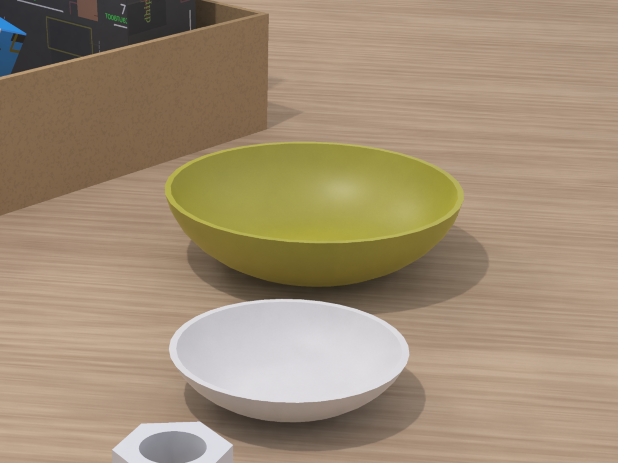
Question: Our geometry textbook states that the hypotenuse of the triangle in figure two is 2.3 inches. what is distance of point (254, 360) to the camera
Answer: 27.4 inches

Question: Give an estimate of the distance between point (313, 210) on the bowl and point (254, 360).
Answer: 7 inches

